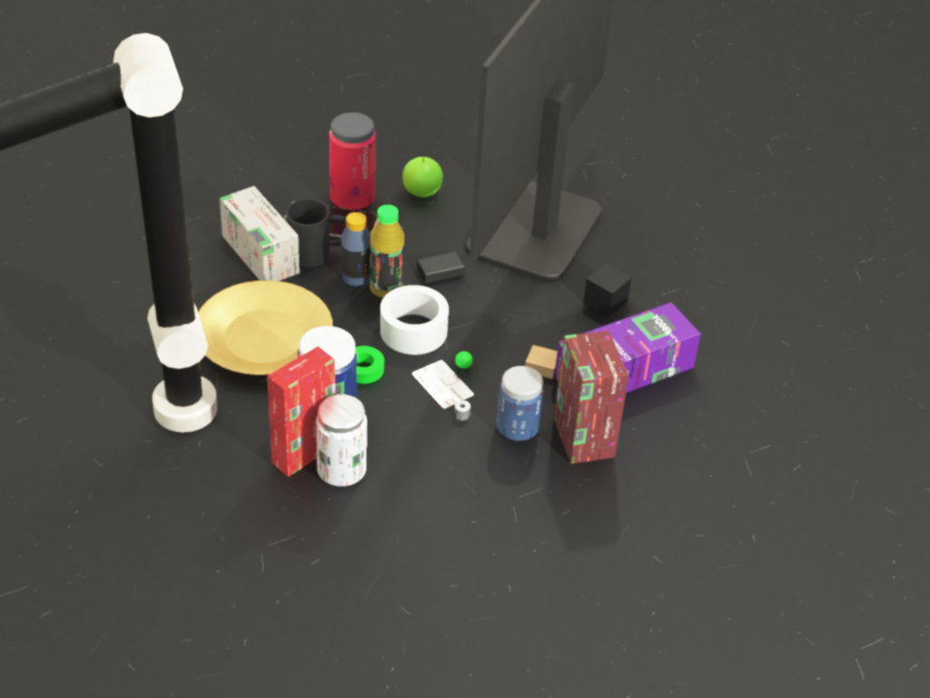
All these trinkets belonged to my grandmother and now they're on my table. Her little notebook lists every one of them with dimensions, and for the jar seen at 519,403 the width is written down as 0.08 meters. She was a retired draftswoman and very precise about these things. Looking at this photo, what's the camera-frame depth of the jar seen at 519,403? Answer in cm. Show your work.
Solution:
Physical size ≈ 8.0 cm (from the question)
Edge pixels: (499, 401), (541, 405)
Size in pixels = √((541 − 499)² + (405 − 401)²) = 42 px
Focal length ≈ 1560 px
Distance = focal length × physical size ÷ size in pixels = 1560 × 8.0 ÷ 42 = 297.1 cm
